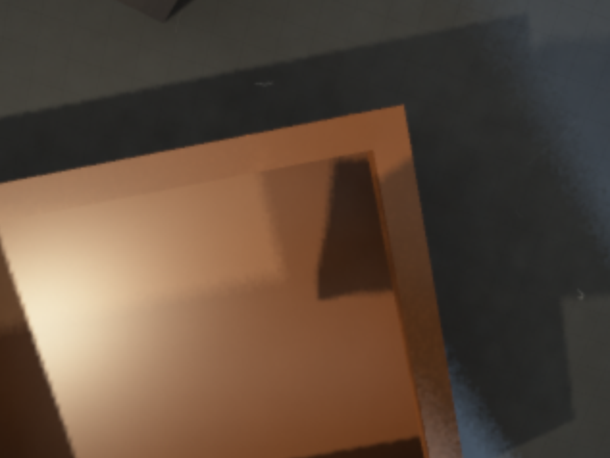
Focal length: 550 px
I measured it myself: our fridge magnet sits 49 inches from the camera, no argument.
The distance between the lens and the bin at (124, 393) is 7 inches.
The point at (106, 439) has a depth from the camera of 7 inches.
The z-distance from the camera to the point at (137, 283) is 6 inches.
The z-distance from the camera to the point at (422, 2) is 6 inches.
